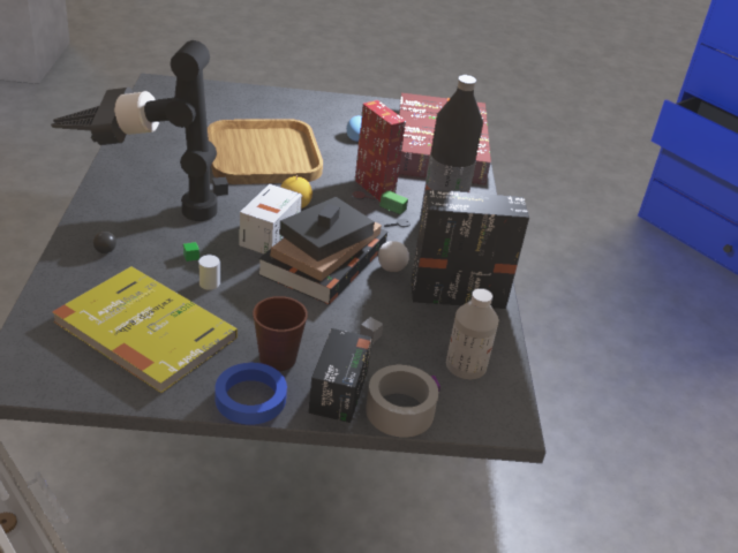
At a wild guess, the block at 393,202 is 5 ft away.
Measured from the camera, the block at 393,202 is 6 ft away.
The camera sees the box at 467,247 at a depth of 5 ft.
